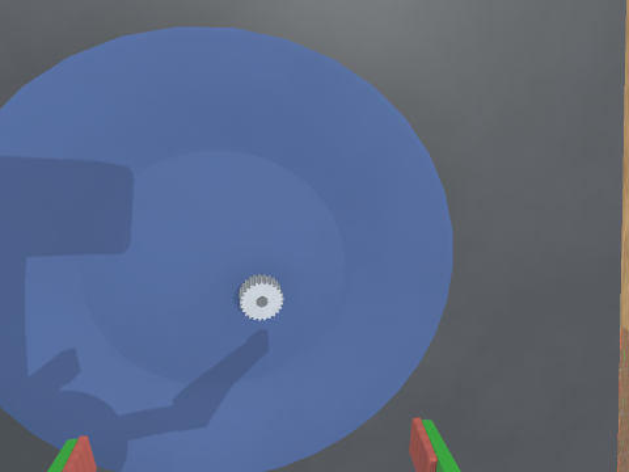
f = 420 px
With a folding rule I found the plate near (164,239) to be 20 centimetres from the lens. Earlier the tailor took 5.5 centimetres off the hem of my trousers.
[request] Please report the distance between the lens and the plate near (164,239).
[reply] 20 centimetres
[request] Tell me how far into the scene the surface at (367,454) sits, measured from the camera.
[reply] 29.2 centimetres
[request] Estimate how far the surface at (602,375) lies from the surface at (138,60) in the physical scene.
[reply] 35.2 centimetres
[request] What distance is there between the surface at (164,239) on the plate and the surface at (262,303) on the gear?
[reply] 5.9 centimetres
